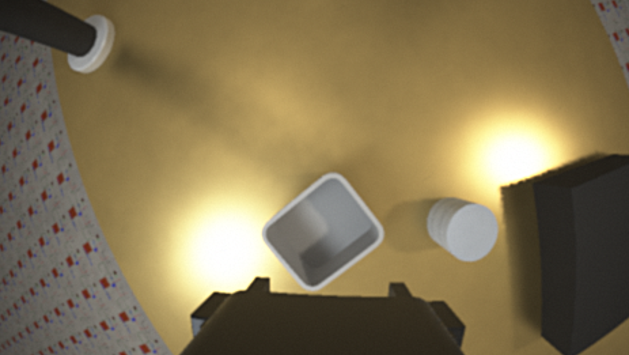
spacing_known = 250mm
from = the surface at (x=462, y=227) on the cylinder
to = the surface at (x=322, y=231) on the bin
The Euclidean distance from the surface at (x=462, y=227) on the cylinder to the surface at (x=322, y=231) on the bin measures 250mm.
